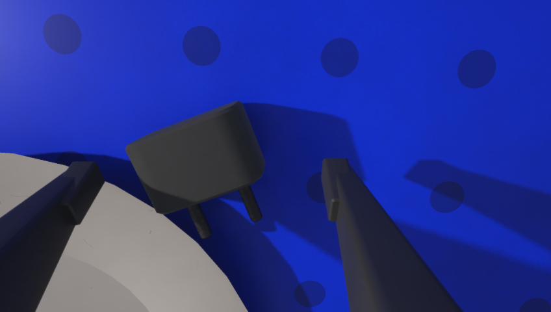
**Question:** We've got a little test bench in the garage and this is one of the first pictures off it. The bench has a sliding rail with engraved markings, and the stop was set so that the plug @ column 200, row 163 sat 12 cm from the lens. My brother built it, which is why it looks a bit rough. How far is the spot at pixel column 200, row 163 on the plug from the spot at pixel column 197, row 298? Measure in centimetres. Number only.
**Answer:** 7.3

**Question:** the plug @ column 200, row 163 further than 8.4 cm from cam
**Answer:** Yes

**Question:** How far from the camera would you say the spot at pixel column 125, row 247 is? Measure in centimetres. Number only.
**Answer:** 14.9

